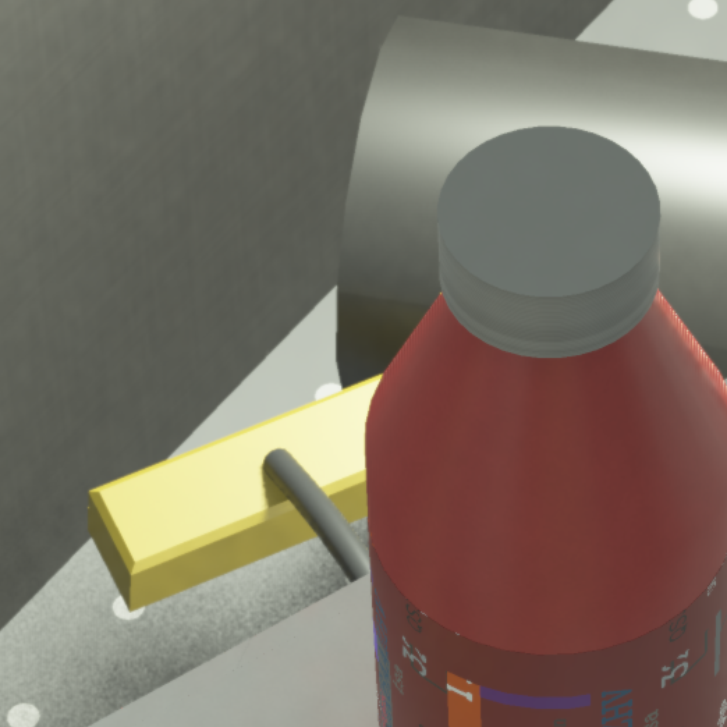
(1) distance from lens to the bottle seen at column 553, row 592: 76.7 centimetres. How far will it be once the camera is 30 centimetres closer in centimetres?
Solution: That would be 46.7 centimetres.
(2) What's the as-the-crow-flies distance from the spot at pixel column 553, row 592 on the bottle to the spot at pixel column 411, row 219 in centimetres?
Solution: 60.6 centimetres
